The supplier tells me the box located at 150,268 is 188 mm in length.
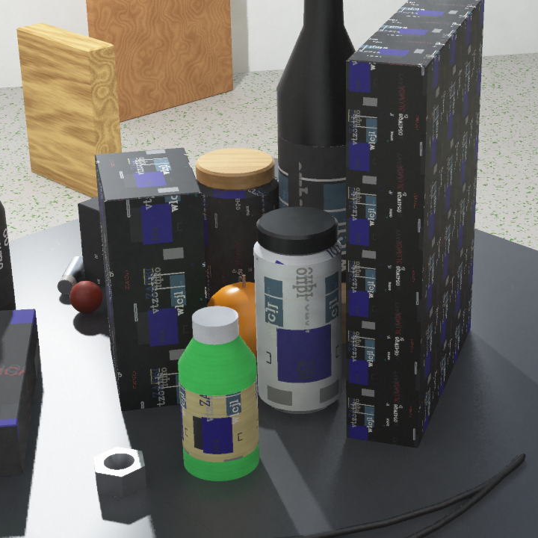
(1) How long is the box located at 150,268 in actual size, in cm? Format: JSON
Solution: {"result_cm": 18.8}
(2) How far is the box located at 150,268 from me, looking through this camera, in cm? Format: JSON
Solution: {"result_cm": 94.9}
